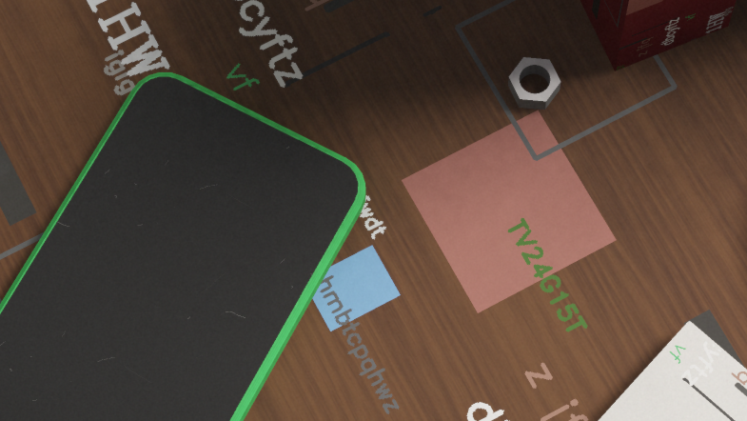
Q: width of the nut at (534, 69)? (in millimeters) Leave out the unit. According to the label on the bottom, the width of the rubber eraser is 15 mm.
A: 14
